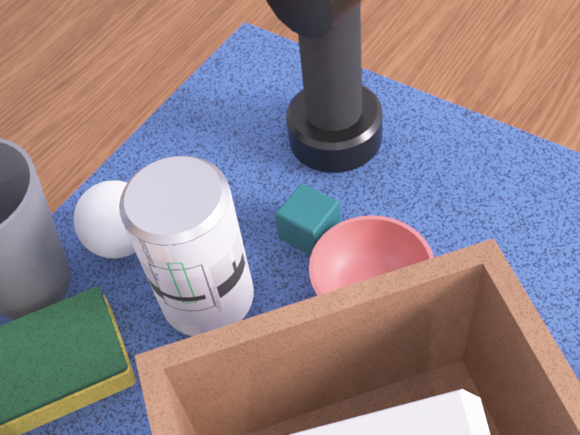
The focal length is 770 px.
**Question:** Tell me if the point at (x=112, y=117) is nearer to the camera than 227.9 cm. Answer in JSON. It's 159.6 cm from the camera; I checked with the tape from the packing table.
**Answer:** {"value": true}

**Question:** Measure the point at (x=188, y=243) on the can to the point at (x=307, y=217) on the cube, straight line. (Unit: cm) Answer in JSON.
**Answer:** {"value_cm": 12.7}

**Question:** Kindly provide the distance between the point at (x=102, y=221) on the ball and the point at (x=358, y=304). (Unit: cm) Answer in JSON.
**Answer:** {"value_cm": 21.8}

